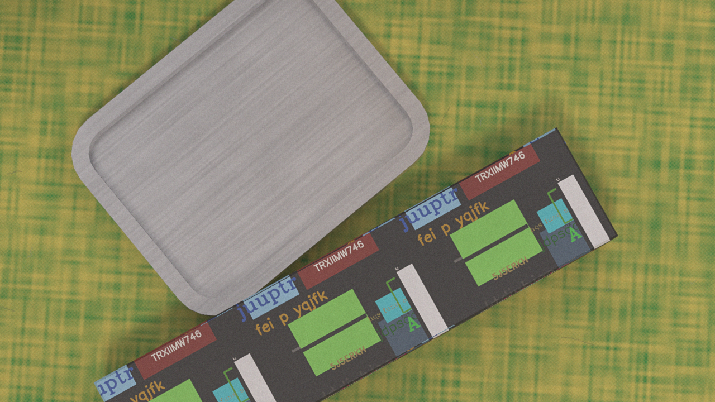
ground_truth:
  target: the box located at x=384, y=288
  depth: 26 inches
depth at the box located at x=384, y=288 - 26 inches
